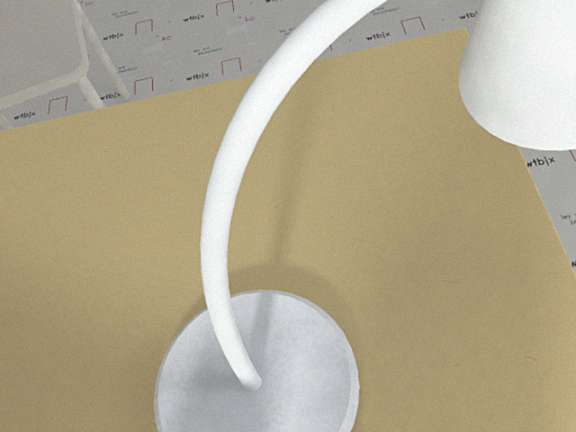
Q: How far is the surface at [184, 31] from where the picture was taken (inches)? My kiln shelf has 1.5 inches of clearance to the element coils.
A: around 81.9 inches
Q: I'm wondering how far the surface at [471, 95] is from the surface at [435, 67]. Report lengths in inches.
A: around 11.2 inches
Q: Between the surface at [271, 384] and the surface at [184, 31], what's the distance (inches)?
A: around 73.2 inches
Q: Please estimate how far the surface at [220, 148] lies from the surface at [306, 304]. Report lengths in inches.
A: around 9.4 inches
